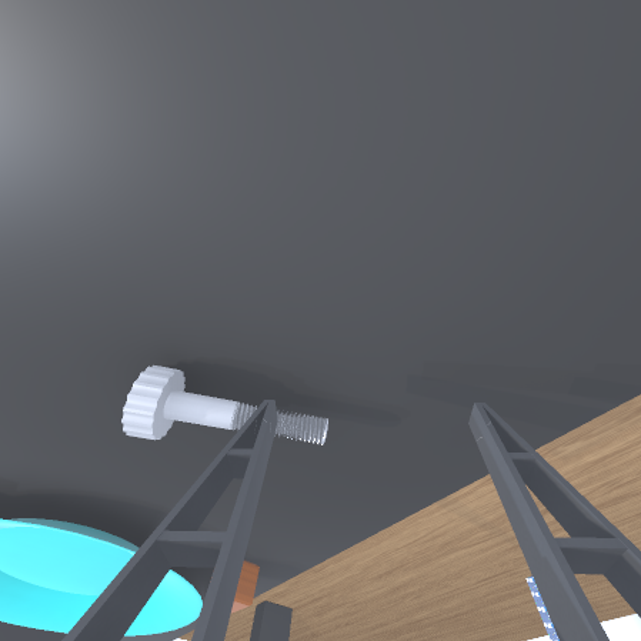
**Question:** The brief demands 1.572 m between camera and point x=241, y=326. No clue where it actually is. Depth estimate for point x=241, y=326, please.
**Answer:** 0.128 m

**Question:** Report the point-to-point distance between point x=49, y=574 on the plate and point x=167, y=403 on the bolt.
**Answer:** 0.271 m

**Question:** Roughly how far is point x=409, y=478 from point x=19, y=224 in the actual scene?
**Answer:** 0.207 m

